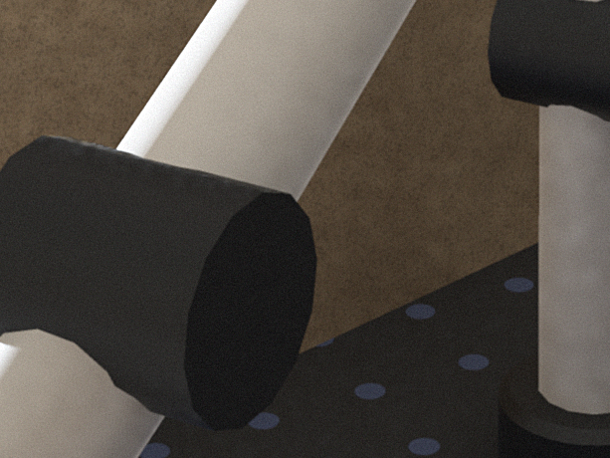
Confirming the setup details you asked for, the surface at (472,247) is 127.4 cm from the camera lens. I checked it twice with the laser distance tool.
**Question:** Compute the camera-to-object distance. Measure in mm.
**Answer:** 1274 millimetres.

